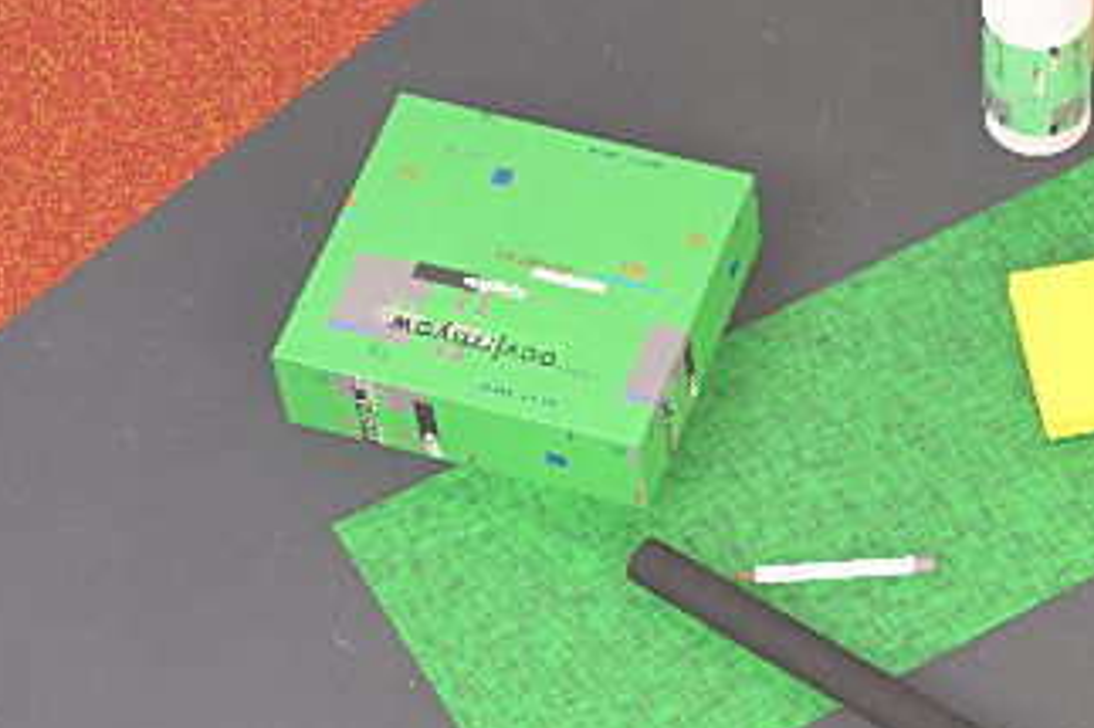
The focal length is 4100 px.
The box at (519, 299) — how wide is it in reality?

0.2 meters

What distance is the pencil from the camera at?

2.04 meters

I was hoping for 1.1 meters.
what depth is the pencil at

2.04 meters

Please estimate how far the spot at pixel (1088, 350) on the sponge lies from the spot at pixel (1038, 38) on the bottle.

0.17 meters

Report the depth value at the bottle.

2.11 meters

